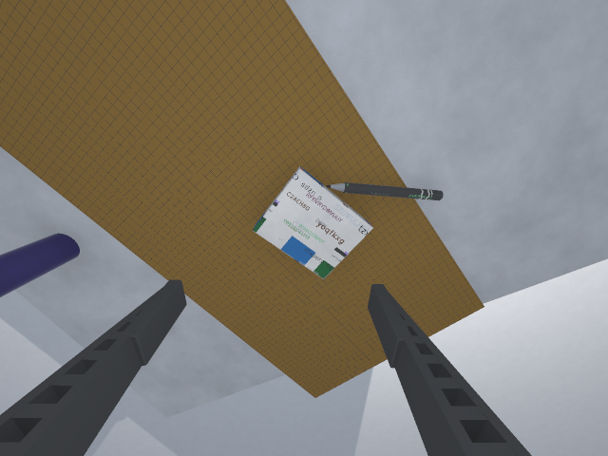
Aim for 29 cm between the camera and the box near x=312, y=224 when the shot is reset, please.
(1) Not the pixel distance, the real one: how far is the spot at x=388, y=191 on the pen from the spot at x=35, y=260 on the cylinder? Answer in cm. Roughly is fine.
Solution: 35 cm
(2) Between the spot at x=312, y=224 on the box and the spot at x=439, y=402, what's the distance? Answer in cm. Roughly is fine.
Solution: 17 cm
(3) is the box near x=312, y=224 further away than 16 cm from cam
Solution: yes
